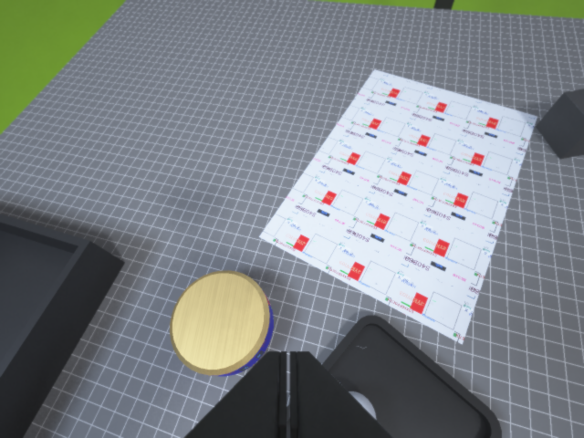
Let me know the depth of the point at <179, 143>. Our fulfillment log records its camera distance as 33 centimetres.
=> 33 centimetres
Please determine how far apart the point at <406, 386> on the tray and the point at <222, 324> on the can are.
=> Approximately 13 centimetres
